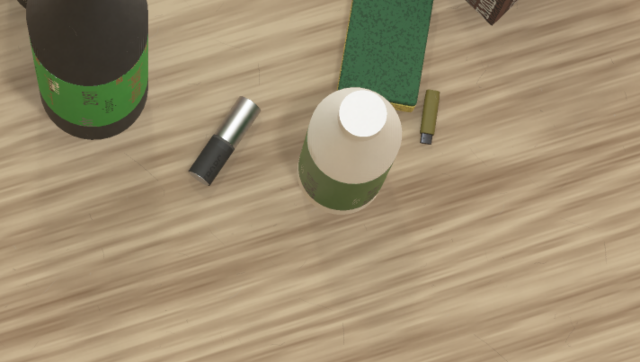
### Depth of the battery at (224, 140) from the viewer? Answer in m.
1.59

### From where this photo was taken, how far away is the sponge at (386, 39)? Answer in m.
1.6

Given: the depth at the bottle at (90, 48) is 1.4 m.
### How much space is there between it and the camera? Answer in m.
1.4

